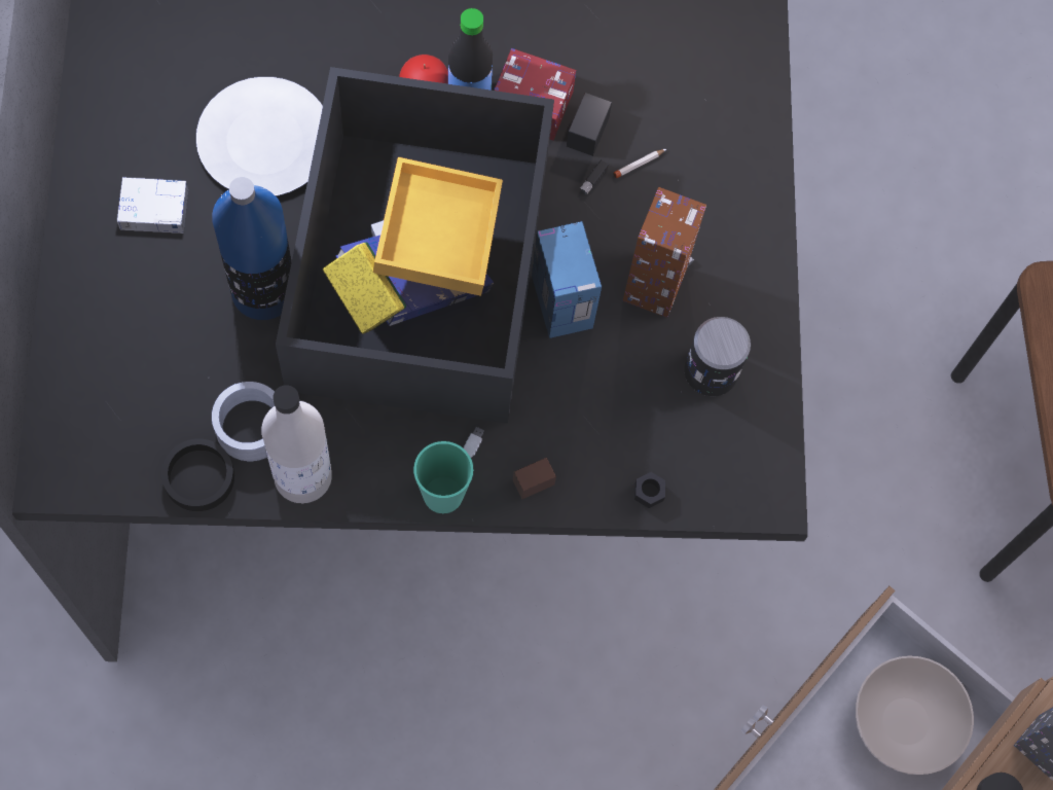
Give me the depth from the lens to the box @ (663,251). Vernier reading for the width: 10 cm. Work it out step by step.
Physical span = 10.0 cm (as stated)
Opposite edges: (637, 243), (688, 261)
Span in pixels = √((688 - 637)² + (261 - 243)²) = 54 px
Focal length ≈ 1870 px
Depth = focal length × physical span / span in pixels = 1870 × 10.0 / 54 = 346.3 cm
